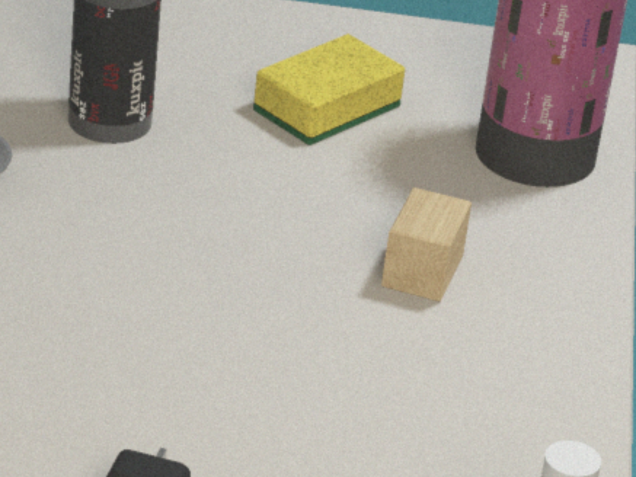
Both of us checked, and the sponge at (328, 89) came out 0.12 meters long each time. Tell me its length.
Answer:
0.12 meters
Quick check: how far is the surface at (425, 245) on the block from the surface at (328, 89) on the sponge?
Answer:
around 0.24 meters
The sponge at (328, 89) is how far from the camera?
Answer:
around 2.15 meters
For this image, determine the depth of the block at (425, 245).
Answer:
around 1.96 meters
